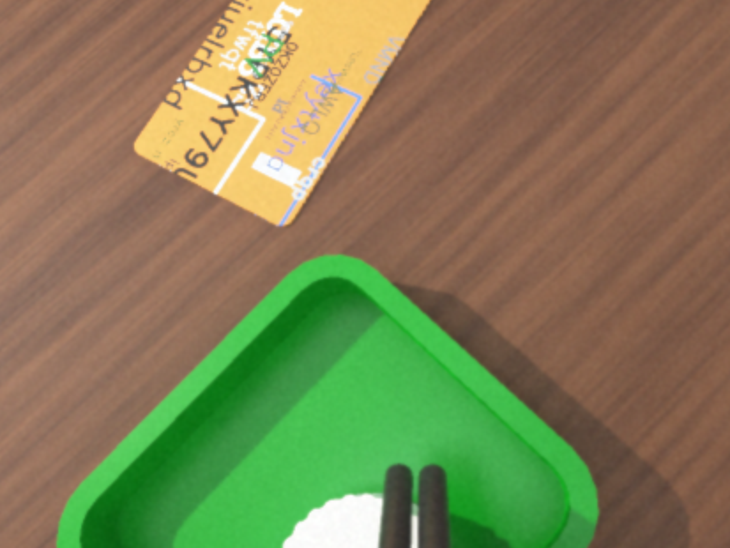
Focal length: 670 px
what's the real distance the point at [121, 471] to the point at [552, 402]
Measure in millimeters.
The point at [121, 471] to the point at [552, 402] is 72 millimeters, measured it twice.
72
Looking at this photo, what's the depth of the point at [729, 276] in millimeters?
111
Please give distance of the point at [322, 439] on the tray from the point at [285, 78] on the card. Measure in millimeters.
75
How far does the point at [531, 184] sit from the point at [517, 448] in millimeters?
49
